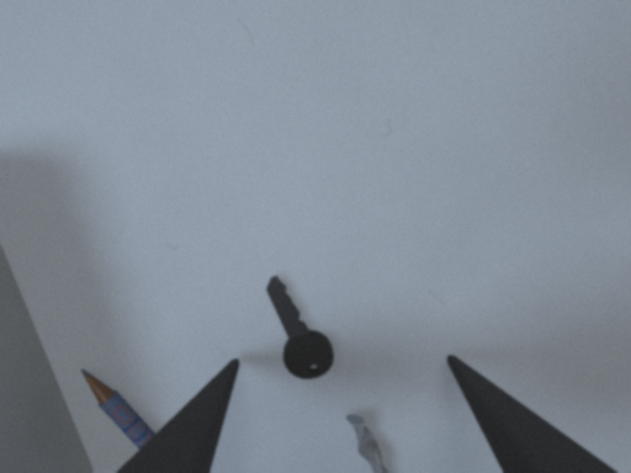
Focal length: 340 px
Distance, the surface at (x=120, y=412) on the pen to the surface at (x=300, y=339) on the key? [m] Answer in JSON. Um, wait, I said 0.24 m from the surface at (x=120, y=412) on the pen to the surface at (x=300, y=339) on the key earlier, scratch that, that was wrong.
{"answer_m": 0.076}
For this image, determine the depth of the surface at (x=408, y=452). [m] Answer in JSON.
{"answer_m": 0.147}
